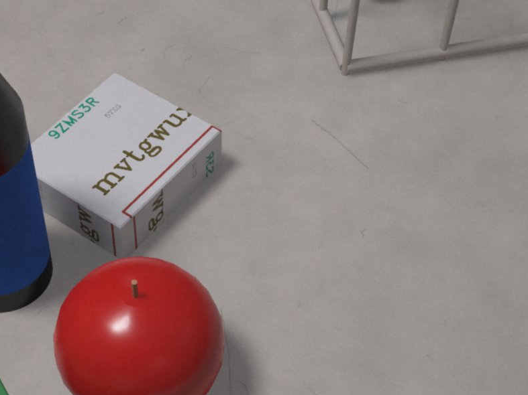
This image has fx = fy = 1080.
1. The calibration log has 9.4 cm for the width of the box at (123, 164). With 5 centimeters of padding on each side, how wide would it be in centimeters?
19.4
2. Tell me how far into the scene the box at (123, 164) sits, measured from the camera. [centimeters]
59.1
